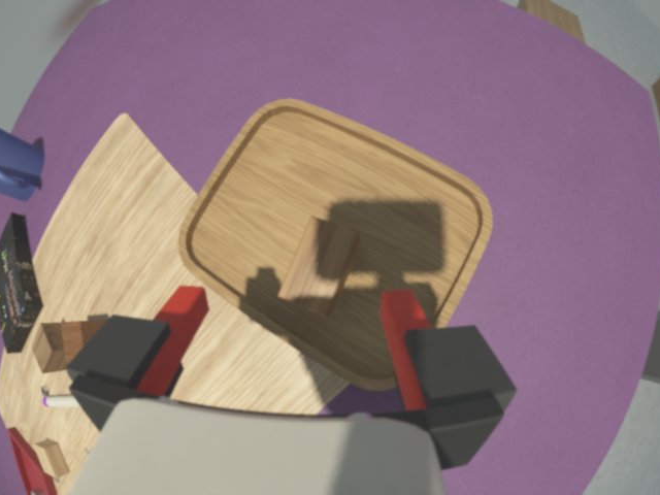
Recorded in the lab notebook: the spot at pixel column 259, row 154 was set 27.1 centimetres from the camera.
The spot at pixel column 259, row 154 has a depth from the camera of 27.1 centimetres.
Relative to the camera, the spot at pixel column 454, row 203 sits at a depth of 23.9 centimetres.
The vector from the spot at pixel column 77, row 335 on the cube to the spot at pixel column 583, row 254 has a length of 54.4 centimetres.
